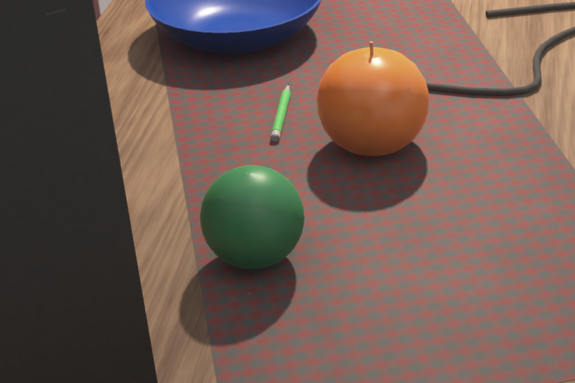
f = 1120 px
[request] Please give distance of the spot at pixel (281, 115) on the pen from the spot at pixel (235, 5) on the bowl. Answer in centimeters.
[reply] Roughly 22 centimetres
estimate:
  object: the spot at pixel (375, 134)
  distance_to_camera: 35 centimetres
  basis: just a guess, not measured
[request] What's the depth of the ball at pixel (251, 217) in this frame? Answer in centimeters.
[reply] Roughly 68.9 centimetres
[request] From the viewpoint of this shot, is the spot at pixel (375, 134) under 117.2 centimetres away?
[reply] Yes
